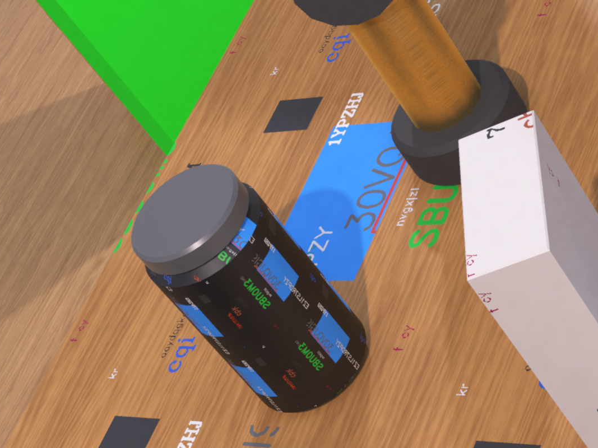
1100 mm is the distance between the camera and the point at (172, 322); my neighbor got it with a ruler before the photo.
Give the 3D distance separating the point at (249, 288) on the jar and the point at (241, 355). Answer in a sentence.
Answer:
I get 53 mm.
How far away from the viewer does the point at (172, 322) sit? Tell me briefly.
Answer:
1100 mm.
